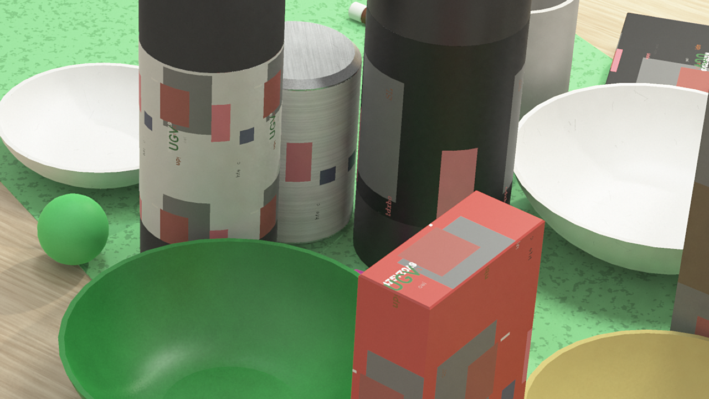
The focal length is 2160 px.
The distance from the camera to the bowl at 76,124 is 132.5 cm.
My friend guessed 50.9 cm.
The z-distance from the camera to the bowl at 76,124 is 132.5 cm.
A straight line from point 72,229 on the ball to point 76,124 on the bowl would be 15.5 cm long.
